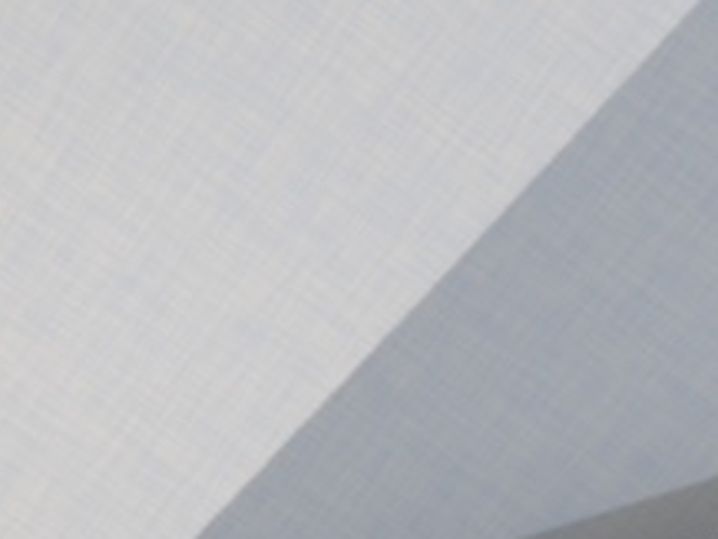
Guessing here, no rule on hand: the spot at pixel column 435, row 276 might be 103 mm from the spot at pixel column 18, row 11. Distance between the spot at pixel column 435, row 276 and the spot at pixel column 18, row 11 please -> 98 mm
